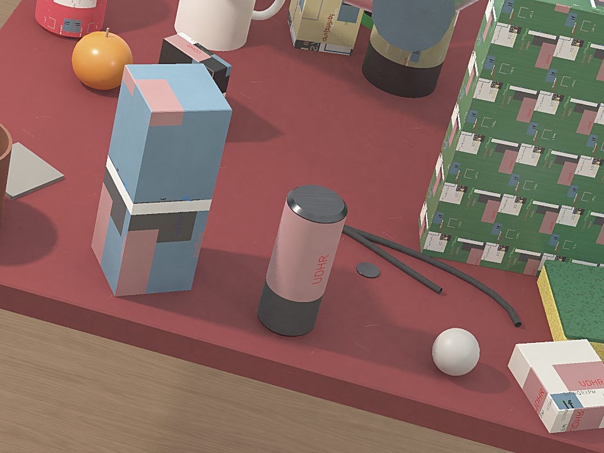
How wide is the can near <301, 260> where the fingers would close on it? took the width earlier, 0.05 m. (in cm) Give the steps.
True size ≈ 5.0 cm (as stated)
So the width is 5.0 cm.
